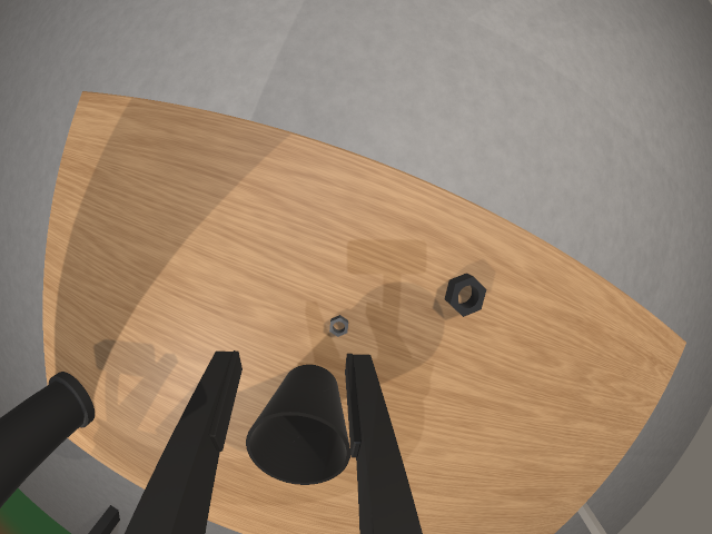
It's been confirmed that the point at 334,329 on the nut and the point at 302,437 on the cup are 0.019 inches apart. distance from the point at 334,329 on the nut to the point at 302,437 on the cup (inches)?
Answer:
That 0.019 inches doesn't fit this picture. I'd estimate 4.2 inches.
